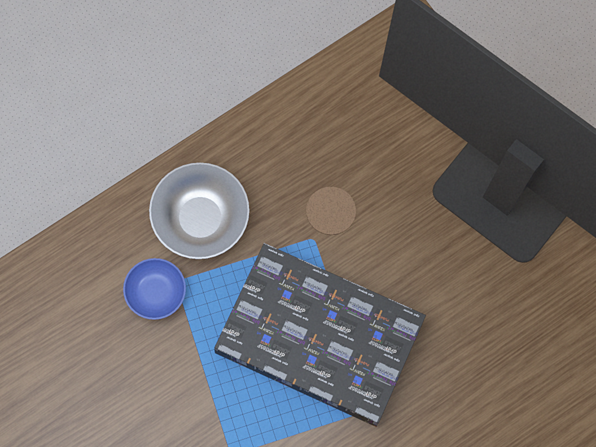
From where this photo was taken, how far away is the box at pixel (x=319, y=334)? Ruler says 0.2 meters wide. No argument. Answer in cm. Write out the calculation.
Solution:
True span ~ 20.0 cm (as stated)
Edge pixels: (294, 389), (344, 279)
Apparent span = sqrt((344 - 294)**2 + (389 - 279)**2) = 121 px
Focal length ~ 1470 px
Depth = focal length * true span / apparent span = 1470 * 20.0 / 121 = 243.0 cm
